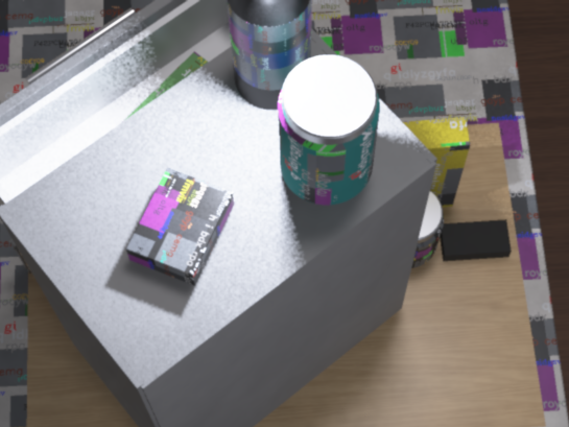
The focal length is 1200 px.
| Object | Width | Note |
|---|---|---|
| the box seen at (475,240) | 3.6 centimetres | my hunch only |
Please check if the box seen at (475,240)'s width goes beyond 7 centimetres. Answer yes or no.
No
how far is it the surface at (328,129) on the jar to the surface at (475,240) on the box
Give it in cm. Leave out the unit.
58.9
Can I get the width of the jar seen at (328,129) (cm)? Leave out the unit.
8.5
